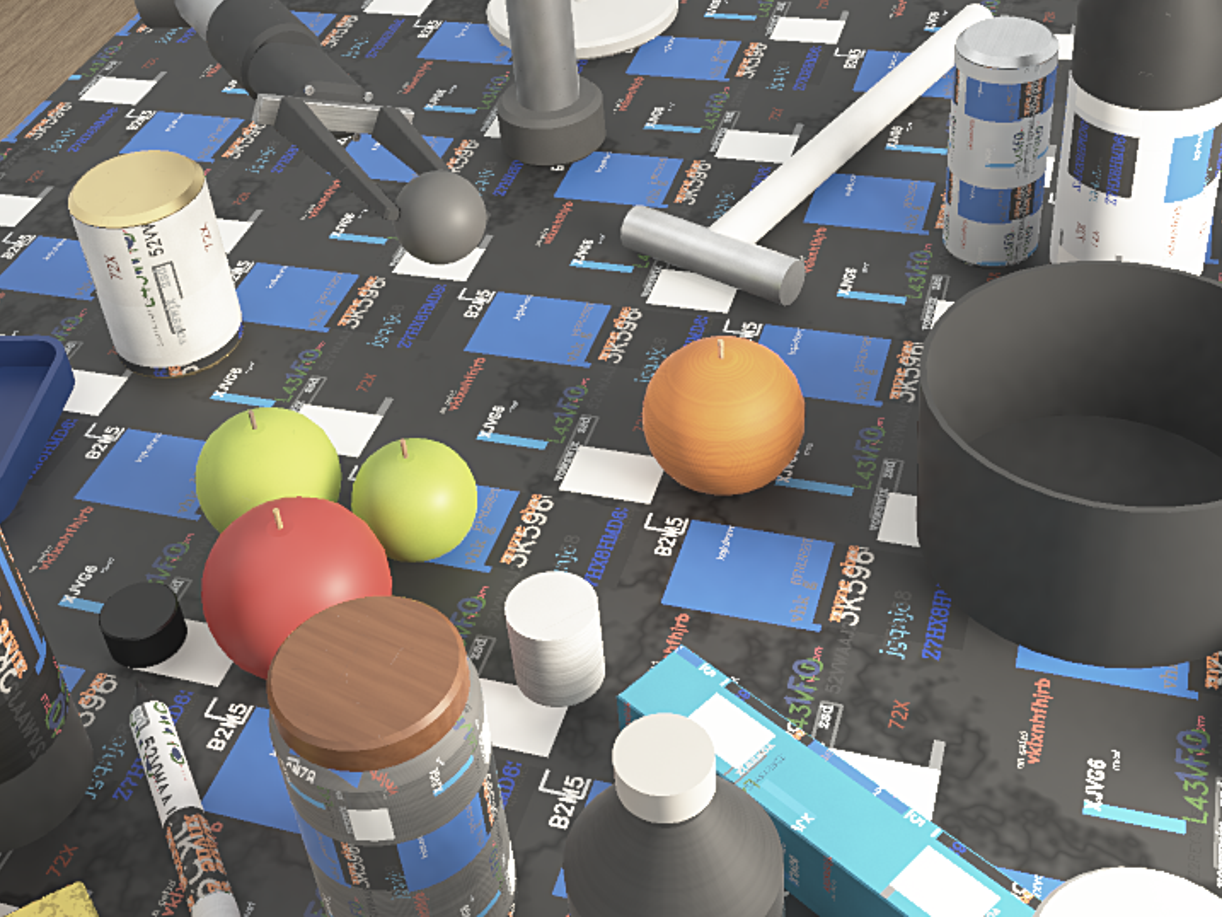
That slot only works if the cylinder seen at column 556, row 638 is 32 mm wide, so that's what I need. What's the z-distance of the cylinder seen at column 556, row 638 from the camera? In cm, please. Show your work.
Physical size: about 3.9 cm
Edges: (512, 646), (601, 631)
Size in the image = sqrt((601 - 512)^2 + (646 - 631)^2) = 90 px
Focal length: about 1650 px
Distance = focal length * physical size / size in the image = 1650 * 3.9 / 90 = 71.5 cm
